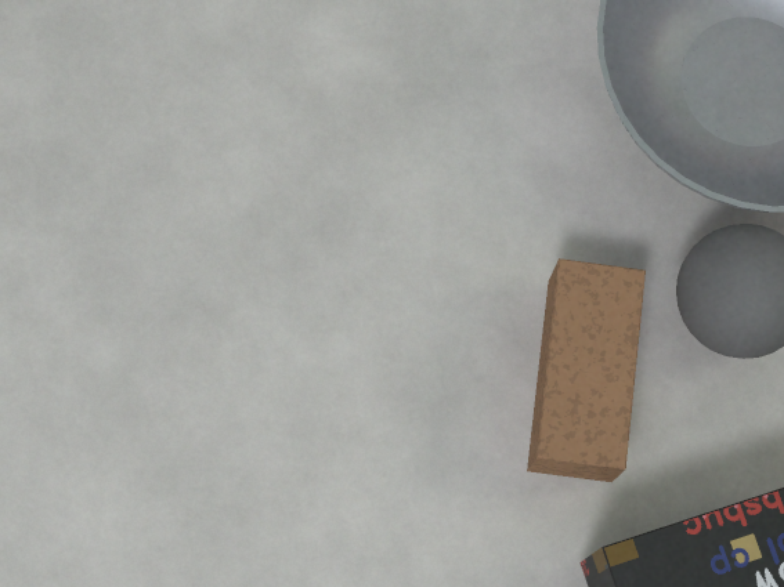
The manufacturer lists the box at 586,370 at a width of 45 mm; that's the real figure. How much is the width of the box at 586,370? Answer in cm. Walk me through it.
True span ~ 4.5 cm (as stated)
No estimate is needed, so the answer is 4.5 cm.
